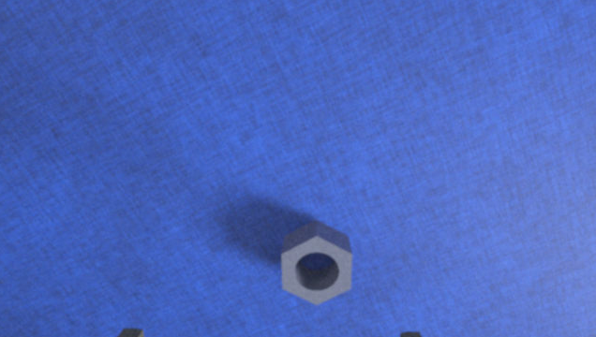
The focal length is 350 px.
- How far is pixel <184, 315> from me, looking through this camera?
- 22.9 centimeters.
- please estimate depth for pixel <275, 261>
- 21.4 centimeters.
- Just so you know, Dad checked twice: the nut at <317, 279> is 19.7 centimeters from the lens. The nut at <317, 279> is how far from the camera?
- 19.7 centimeters.
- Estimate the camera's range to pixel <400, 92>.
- 17.3 centimeters.
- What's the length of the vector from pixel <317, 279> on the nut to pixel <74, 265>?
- 14.4 centimeters.
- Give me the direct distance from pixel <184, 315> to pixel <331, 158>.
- 13.6 centimeters.
